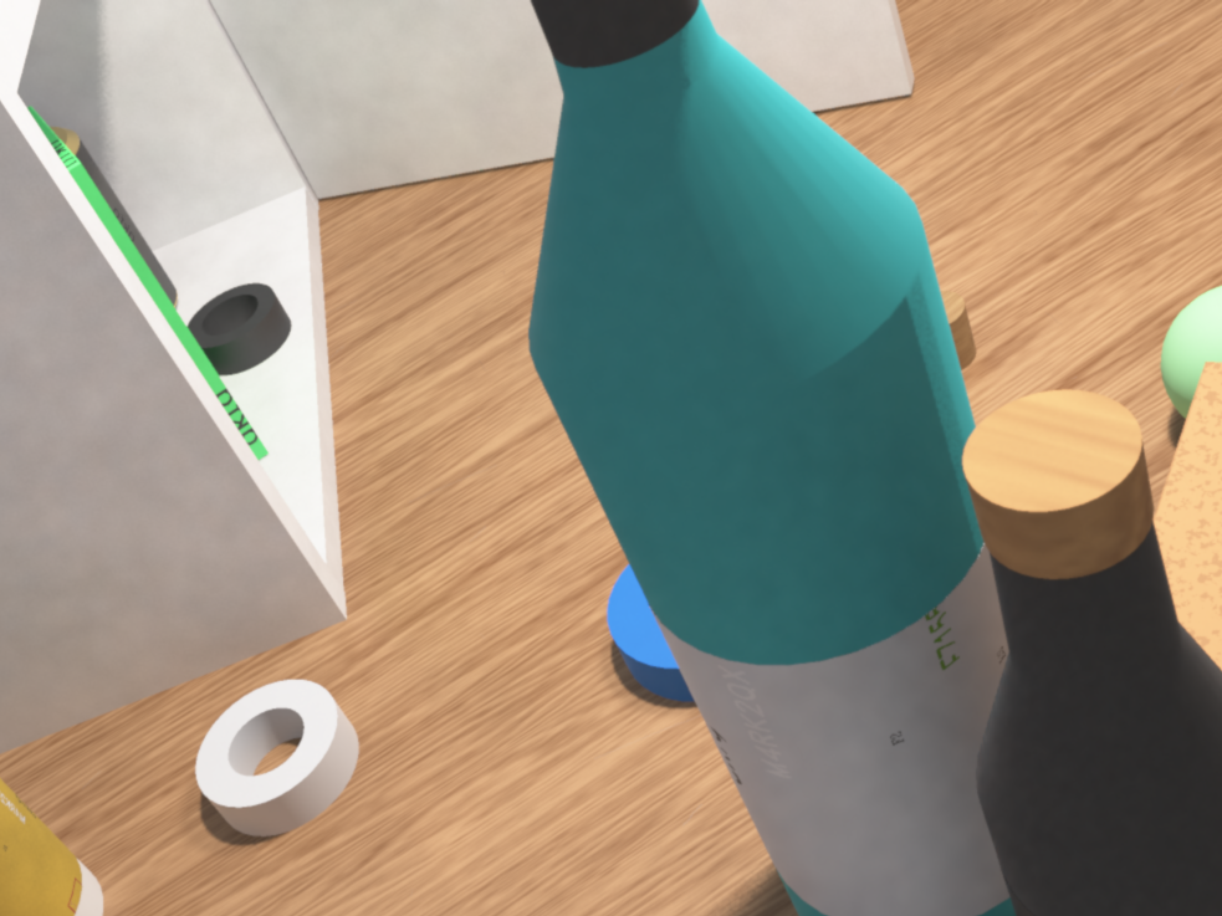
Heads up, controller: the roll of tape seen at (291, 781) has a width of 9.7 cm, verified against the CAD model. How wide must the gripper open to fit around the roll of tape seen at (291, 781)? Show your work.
Real size = 9.7 cm (as stated)
So the width is 9.7 cm.
